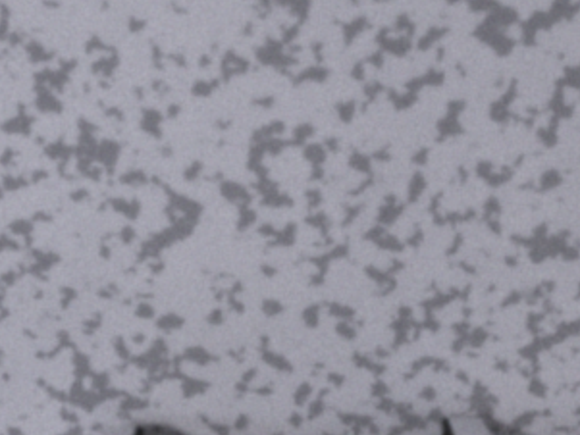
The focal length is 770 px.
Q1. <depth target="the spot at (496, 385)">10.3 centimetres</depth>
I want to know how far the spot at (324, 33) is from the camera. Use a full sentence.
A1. The range from the camera to the spot at (324, 33) is 8.8 centimetres.

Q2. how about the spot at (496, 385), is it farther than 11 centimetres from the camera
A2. Nope

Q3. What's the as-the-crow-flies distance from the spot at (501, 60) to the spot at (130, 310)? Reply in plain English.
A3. Straight-line distance, the spot at (501, 60) to the spot at (130, 310): 5.5 centimetres.

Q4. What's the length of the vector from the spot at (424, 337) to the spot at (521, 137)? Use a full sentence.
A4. The direct distance between the spot at (424, 337) and the spot at (521, 137) works out to 2.9 centimetres.

